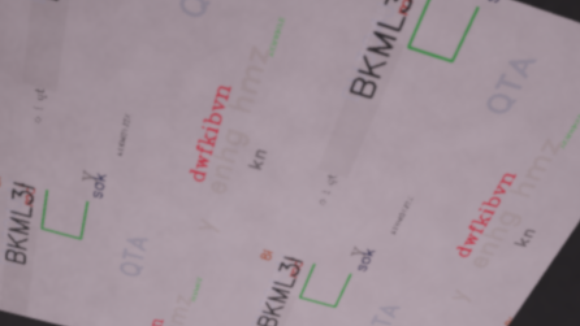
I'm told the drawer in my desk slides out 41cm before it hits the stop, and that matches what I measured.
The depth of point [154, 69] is 16cm.
